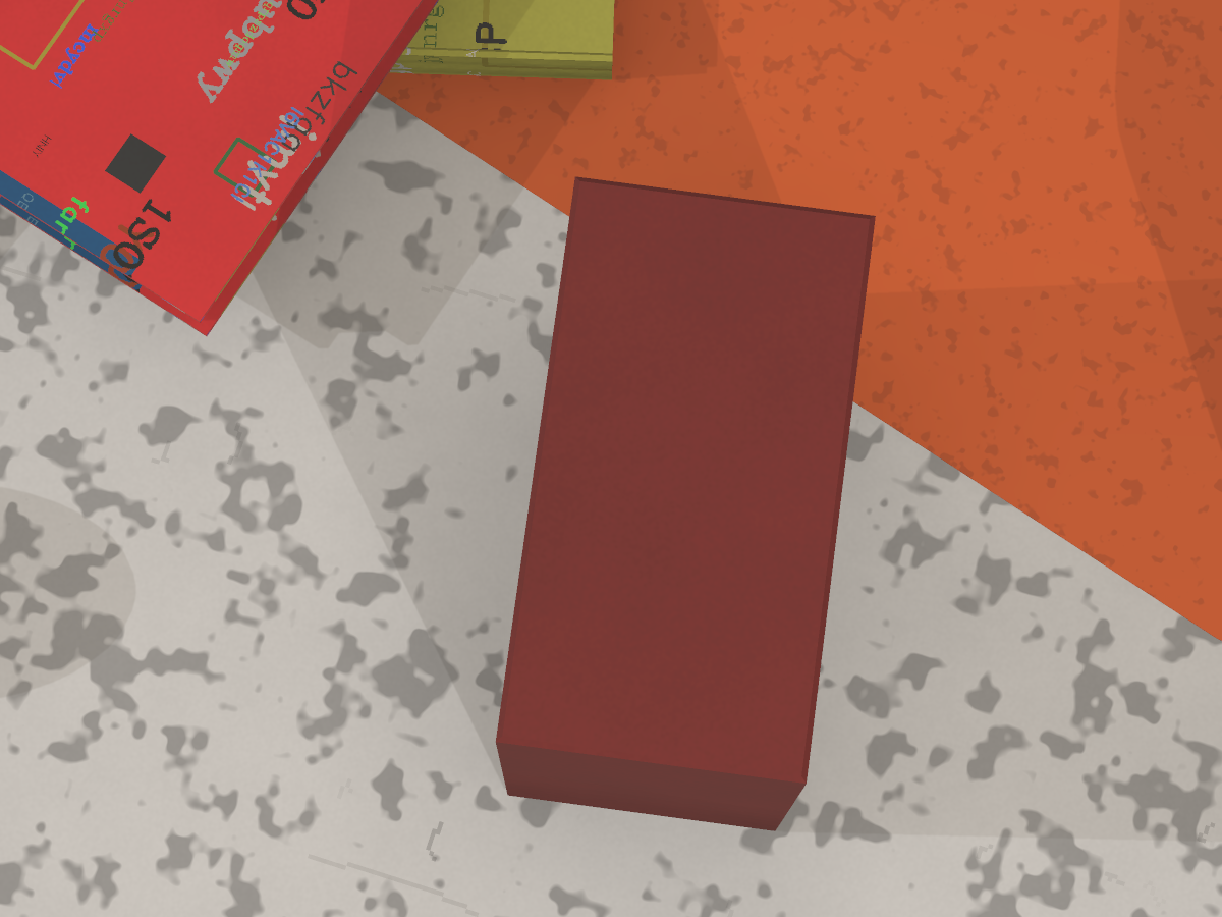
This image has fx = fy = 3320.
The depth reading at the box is 44.5 cm.
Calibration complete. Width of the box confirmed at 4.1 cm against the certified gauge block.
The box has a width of 4.1 cm.
